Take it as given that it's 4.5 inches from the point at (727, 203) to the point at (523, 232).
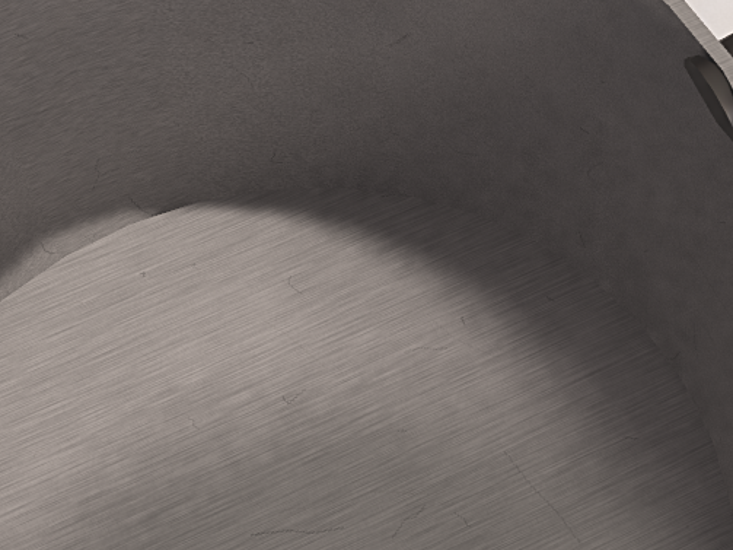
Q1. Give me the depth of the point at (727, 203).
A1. 16.4 inches

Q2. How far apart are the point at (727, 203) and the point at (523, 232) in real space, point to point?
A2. 4.5 inches

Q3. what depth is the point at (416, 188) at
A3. 21 inches

